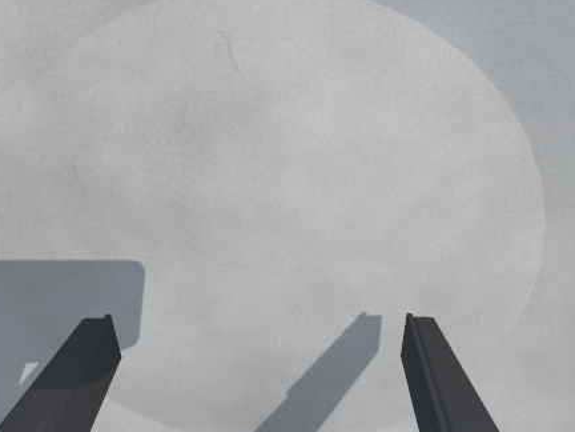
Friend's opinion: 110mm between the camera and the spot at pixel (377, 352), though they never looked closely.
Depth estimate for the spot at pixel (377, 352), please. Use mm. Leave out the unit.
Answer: 147
